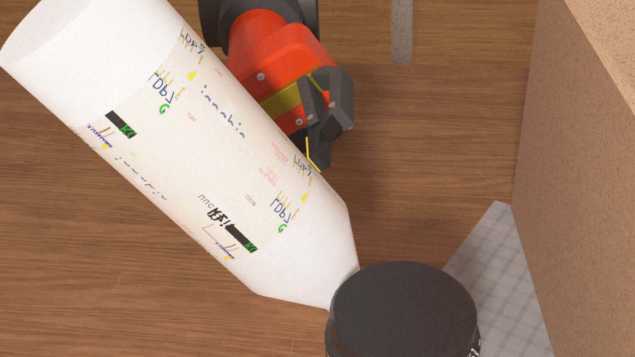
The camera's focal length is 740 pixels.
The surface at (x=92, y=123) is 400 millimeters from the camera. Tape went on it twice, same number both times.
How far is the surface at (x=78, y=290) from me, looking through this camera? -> That's 716 millimeters.
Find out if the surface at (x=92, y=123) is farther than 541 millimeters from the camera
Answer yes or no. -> no
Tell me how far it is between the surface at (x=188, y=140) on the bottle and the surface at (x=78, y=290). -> 366 millimeters
